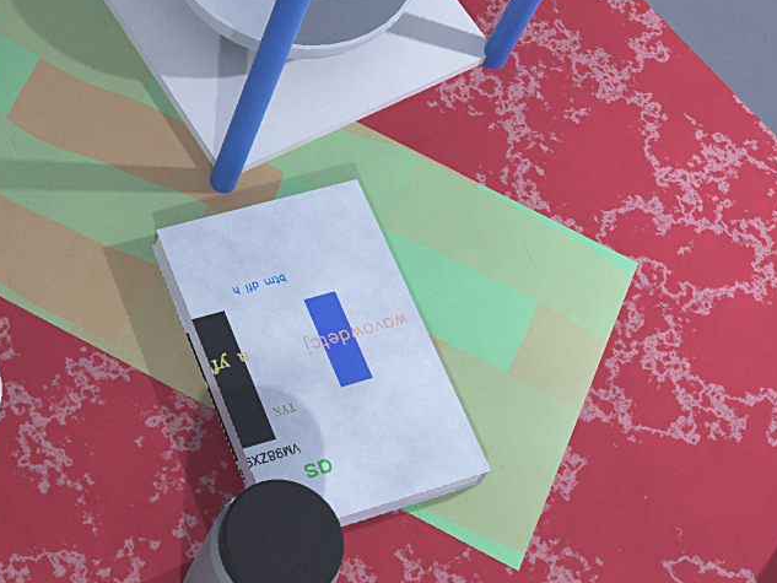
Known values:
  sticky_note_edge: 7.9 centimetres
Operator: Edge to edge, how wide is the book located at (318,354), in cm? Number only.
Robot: 14.1
